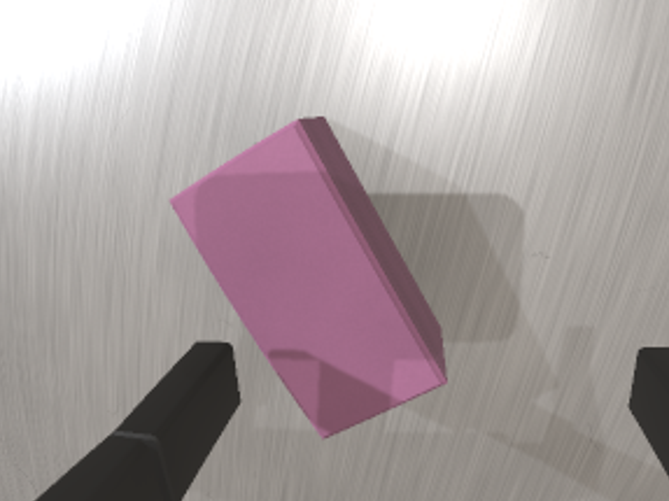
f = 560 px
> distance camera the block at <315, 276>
119 mm
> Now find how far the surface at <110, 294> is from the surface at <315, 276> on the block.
84 mm
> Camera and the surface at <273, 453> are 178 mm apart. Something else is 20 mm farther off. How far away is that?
198 mm
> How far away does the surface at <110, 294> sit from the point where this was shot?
171 mm
